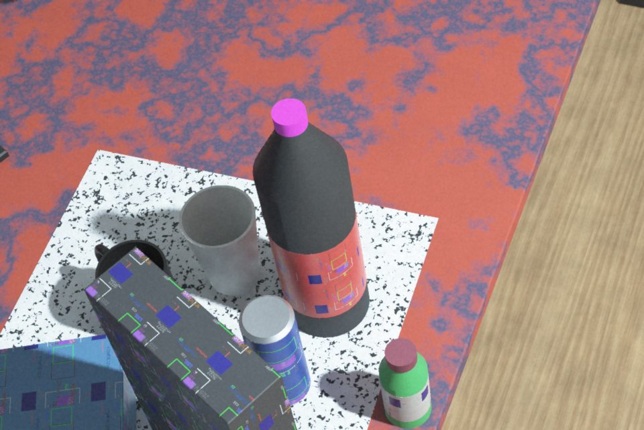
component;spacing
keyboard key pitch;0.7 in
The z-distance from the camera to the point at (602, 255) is 86.5 in.
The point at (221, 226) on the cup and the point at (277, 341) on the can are 8.7 in apart.
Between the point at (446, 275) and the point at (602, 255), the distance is 34.7 in.
